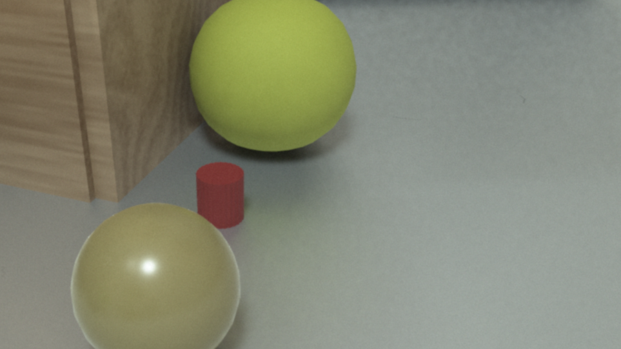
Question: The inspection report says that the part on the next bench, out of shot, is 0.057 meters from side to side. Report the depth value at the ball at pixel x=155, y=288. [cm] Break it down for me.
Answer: True size ≈ 3.8 cm
Opposite edges: (95, 348), (215, 228)
Size in pixels = √((215 − 95)² + (348 − 228)²) = 170 px
Focal length ≈ 670 px
Distance = focal length × true size / size in pixels = 670 × 3.8 / 170 = 15.0 cm
